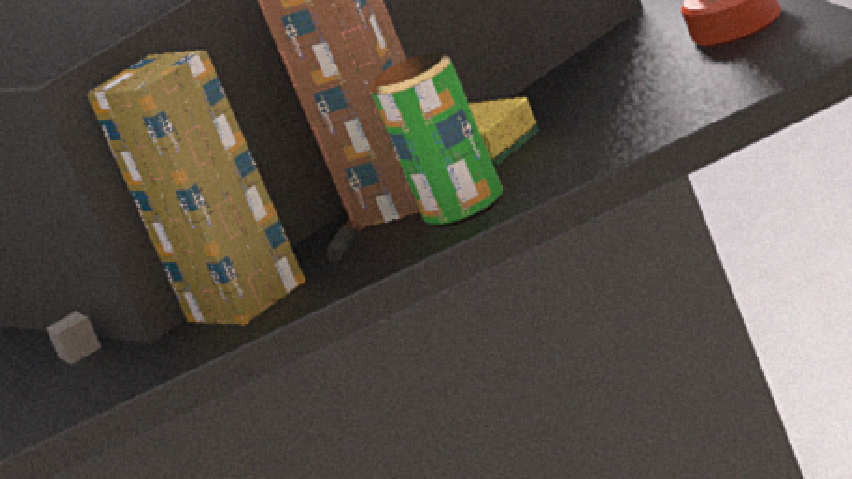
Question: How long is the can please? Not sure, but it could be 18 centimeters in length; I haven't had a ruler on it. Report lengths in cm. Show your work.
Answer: Depth ≈ 189.9 cm
Opposite edges: (404, 60), (470, 219)
Size in pixels = √((470 - 404)² + (219 - 60)²) = 172 px
Focal length ≈ 2470 px
True size = depth × size in pixels / focal length = 189.9 × 172 / 2470 = 13.2 cm
